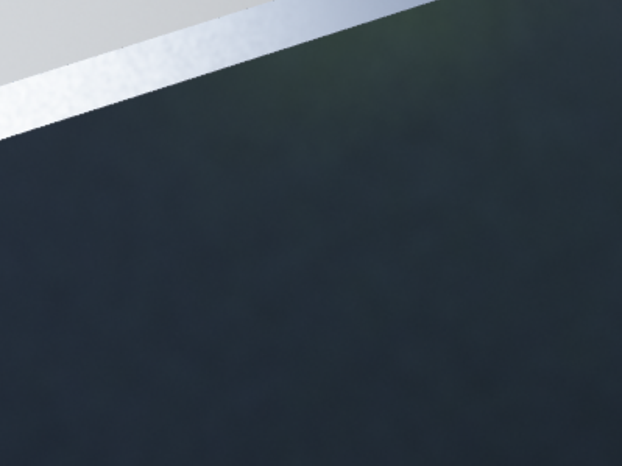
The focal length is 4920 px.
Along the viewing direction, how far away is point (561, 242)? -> 20.2 inches
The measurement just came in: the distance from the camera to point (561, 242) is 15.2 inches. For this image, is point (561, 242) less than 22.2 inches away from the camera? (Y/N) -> Y
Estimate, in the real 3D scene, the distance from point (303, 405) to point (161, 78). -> 1.3 inches
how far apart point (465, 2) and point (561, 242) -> 1 inch
